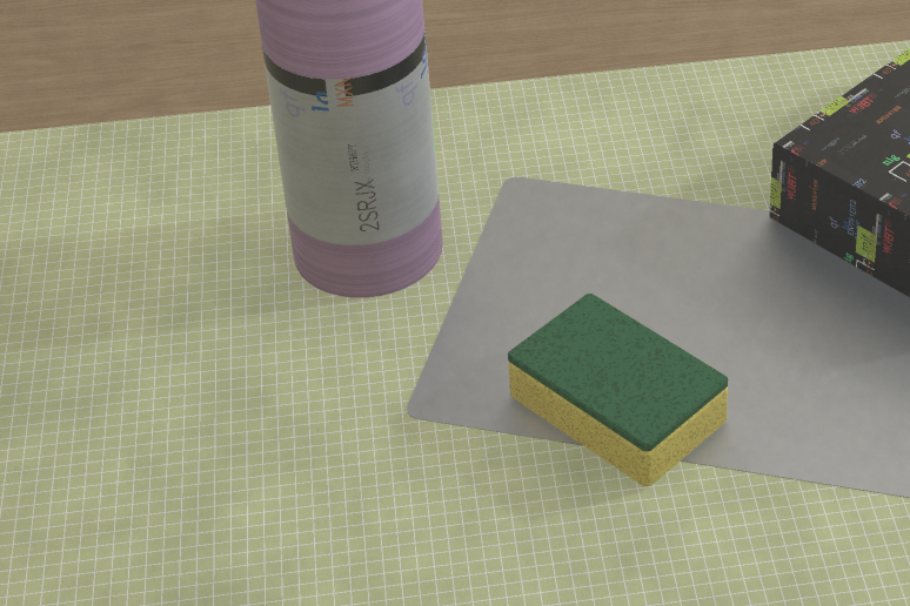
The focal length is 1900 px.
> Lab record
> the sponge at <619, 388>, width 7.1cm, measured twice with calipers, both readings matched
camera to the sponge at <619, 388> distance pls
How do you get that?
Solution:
Real size: about 7.1 cm (your figure)
Endpoints: (579, 441), (654, 332)
Apparent size = sqrt((654 - 579)^2 + (441 - 332)^2) = 132 px
Distance = focal length * real size / apparent size = 1900 * 7.1 / 132 = 102.2 cm
